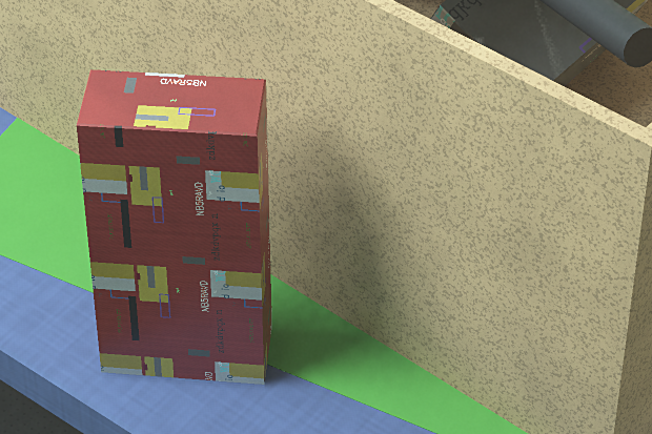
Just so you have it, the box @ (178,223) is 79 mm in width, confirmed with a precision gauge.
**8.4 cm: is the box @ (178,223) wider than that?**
No.

